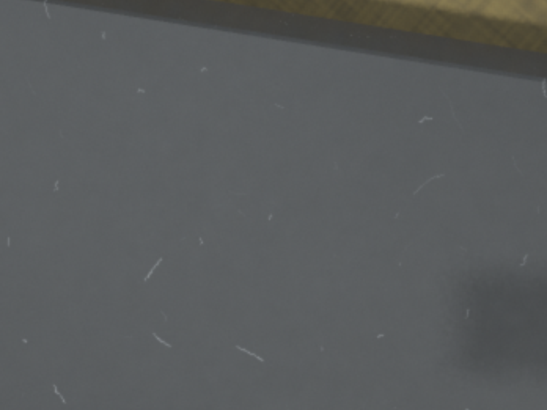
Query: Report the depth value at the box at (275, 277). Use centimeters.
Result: 21
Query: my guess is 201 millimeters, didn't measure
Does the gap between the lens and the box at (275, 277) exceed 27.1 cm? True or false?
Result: false
